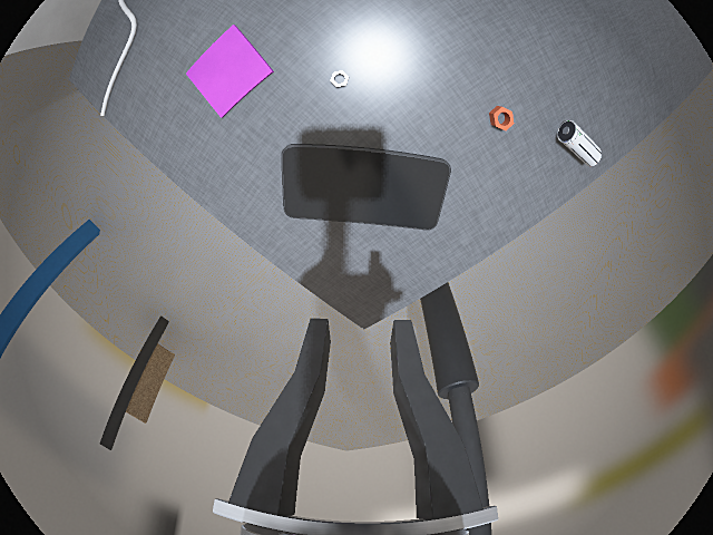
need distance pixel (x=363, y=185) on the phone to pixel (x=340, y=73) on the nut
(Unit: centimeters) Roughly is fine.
10
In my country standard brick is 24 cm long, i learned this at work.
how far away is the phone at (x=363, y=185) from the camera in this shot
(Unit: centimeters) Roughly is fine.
22
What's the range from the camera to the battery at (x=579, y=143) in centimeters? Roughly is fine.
15
